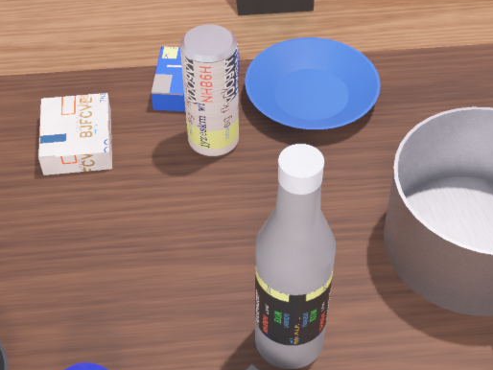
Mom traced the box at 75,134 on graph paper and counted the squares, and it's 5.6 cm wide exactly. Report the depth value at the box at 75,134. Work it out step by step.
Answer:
Actual size = 5.6 cm (from the question)
Edge pixels: (39, 137), (110, 131)
Size in the image = √((110 - 39)² + (137 - 131)²) = 71 px
Focal length ≈ 850 px
Depth = focal length · actual size / size in the image = 850 · 5.6 / 71 = 67.0 cm
